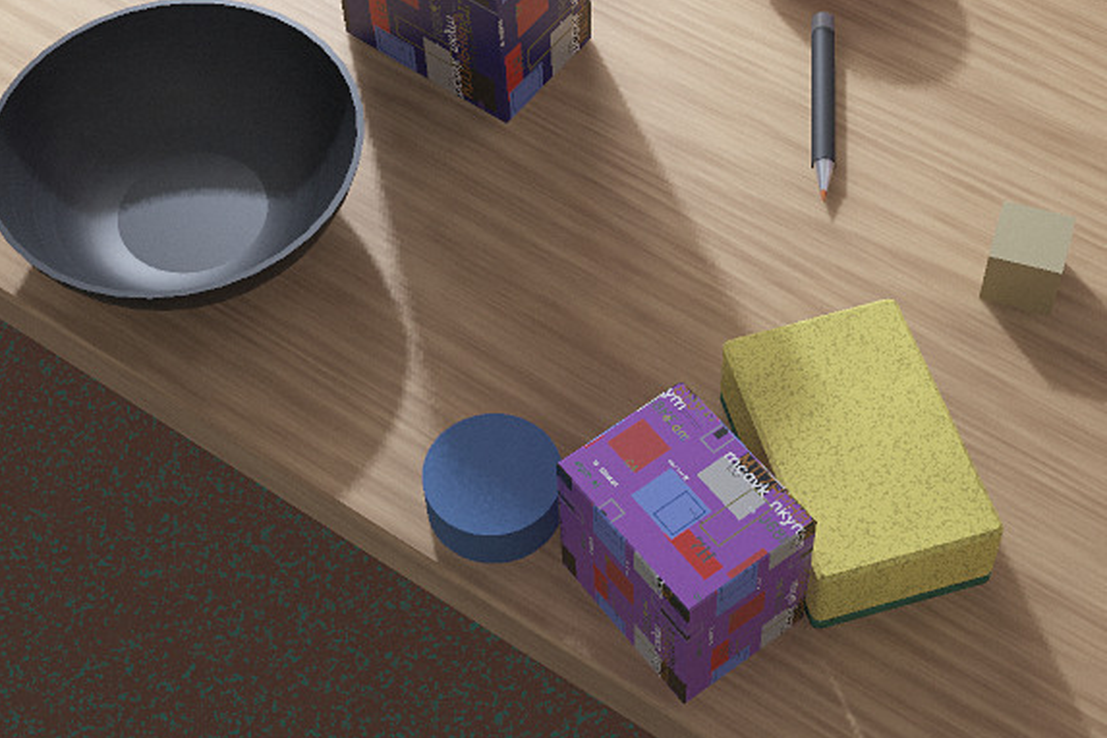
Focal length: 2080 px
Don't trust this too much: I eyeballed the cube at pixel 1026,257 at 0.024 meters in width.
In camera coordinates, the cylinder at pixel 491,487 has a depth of 0.805 meters.
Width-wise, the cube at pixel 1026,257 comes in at 0.029 meters.
